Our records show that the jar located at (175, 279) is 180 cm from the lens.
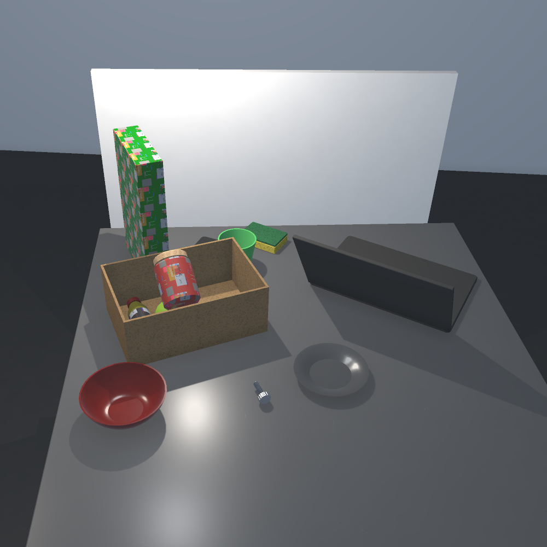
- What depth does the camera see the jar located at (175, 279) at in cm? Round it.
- 180 cm
